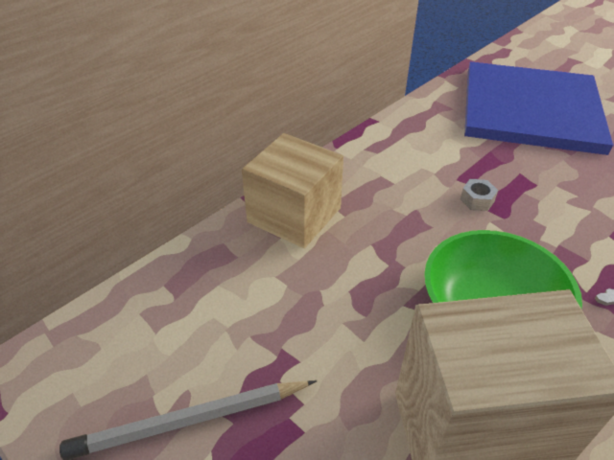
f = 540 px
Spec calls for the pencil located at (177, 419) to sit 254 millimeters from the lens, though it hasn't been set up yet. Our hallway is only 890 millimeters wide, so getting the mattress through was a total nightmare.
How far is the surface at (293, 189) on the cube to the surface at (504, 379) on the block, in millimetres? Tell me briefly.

Around 154 millimeters.

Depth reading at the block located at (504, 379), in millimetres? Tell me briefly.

Depth: 184 millimeters.

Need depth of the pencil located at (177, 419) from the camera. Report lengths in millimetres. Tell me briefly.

239 millimeters or so.

